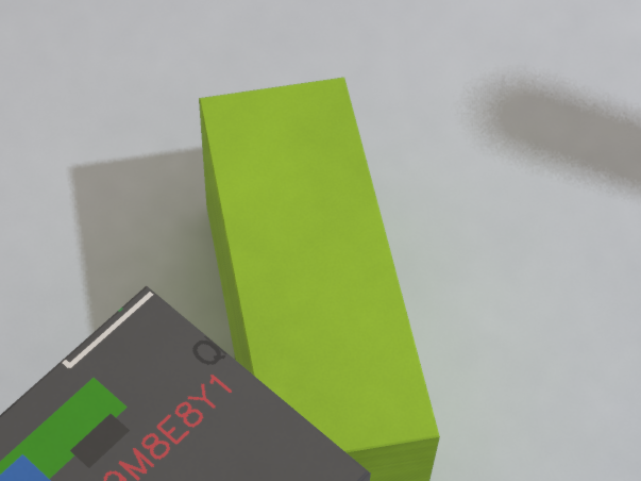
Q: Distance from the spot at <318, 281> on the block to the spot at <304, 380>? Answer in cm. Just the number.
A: 3.2
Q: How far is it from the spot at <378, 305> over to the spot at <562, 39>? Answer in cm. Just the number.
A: 18.2
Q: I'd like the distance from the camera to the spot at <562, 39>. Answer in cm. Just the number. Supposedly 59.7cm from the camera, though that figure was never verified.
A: 54.8
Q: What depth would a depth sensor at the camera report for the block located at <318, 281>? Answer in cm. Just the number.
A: 41.6
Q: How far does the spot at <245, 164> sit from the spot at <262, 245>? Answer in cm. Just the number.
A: 3
